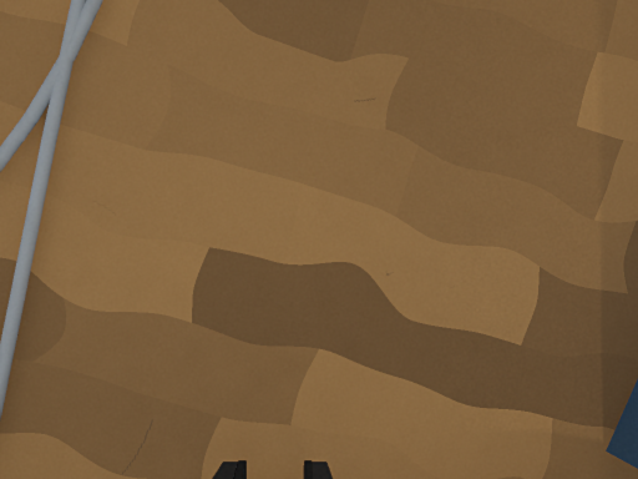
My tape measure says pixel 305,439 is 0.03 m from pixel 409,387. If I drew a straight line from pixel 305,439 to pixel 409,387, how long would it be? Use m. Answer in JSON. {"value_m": 0.03}
